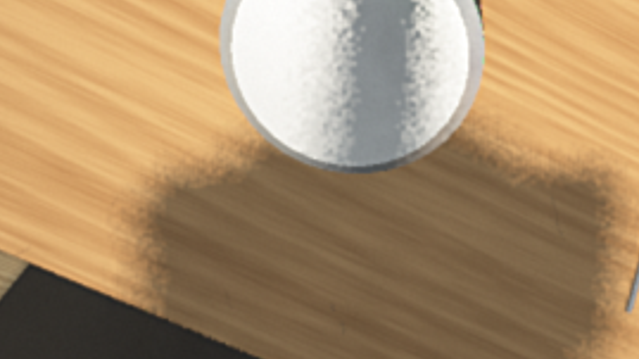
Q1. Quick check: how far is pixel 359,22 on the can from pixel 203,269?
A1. 20.5 centimetres.

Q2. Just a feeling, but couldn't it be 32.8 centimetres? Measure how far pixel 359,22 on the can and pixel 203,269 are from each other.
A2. 20.5 centimetres.

